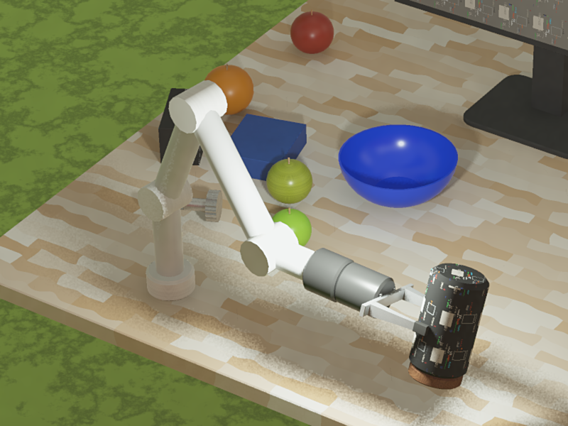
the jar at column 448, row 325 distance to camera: 2.79 meters
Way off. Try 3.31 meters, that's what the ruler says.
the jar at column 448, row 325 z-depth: 3.31 meters
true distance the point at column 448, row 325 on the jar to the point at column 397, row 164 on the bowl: 0.83 meters
